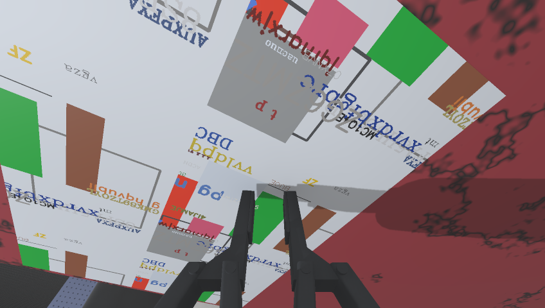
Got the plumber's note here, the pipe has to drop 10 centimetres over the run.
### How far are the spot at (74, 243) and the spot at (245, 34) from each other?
~20.7 centimetres

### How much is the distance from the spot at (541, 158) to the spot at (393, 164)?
~8.4 centimetres

